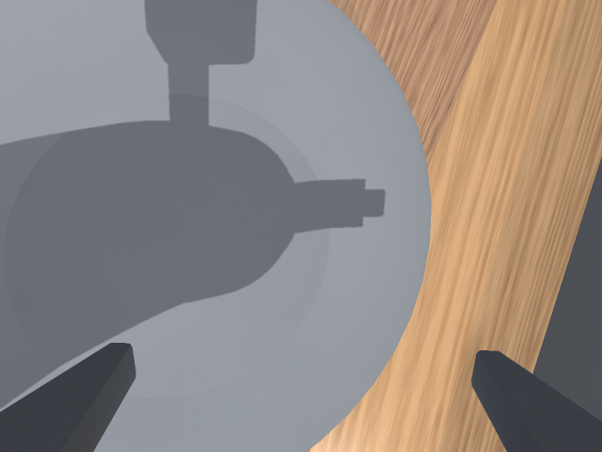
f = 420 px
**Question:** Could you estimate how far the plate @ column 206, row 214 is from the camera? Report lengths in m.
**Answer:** 0.201

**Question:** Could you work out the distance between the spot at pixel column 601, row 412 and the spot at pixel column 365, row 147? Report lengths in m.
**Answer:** 0.496

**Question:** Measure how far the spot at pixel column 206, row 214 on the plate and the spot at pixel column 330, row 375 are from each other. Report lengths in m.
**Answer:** 0.12

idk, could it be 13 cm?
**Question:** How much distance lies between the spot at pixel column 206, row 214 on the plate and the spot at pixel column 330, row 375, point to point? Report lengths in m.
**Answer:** 0.12

